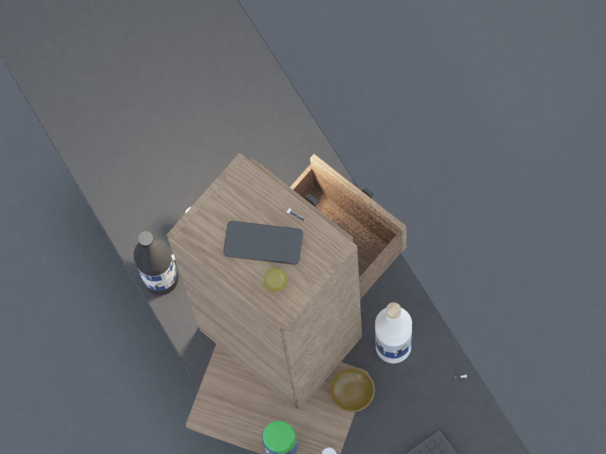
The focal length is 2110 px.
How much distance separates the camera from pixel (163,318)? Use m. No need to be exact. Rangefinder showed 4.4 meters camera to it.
4.4 meters from the camera.
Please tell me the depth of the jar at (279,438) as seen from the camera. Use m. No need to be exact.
Depth: 4.2 meters.
